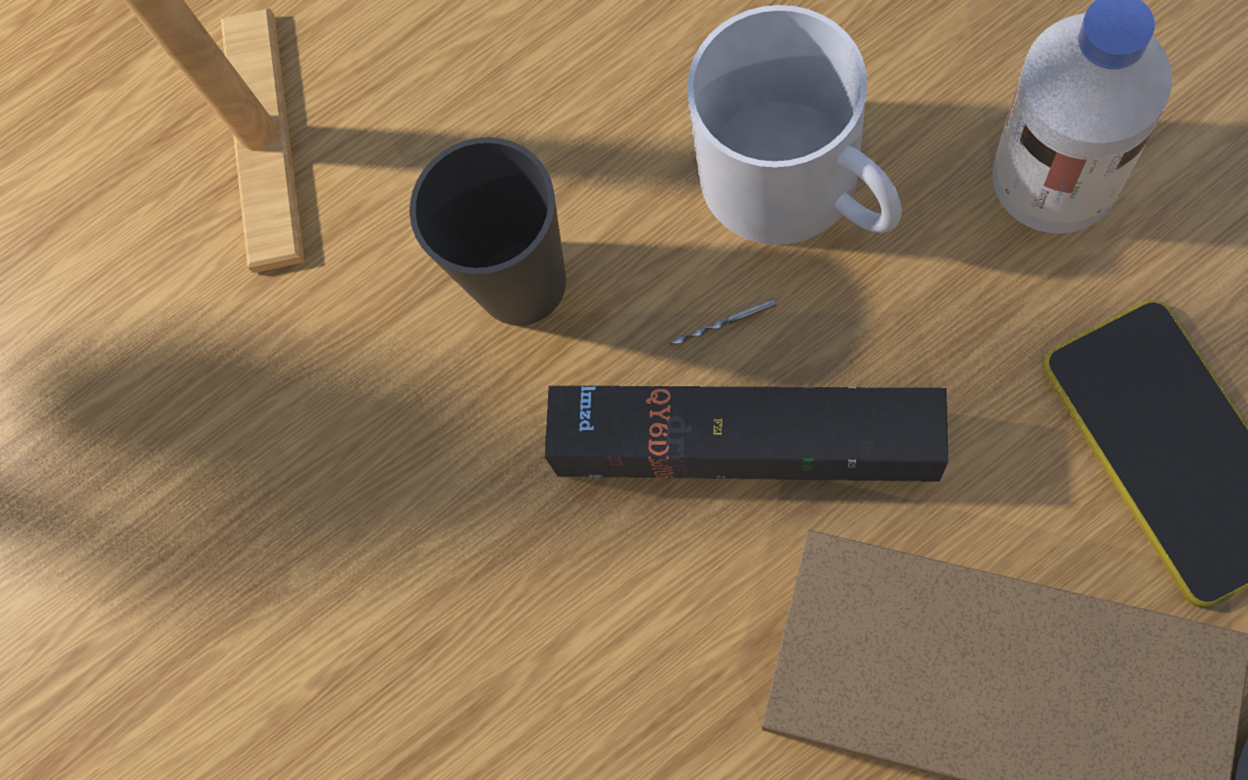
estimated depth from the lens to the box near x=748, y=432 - 28.3 inches
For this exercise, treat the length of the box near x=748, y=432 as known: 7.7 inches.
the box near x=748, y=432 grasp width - 1.9 inches
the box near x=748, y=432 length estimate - 7.7 inches
